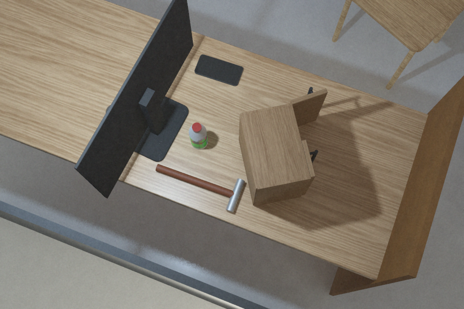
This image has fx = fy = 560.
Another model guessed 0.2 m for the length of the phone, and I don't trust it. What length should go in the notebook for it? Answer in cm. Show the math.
Distance from the camera ≈ 196.0 cm
Edges: (197, 63), (240, 77)
Span in the image = √((240 − 197)² + (77 − 63)²) = 45 px
Actual span = distance from the camera × span in the image ÷ focal length = 196.0 × 45 ÷ 560 = 15.8 cm
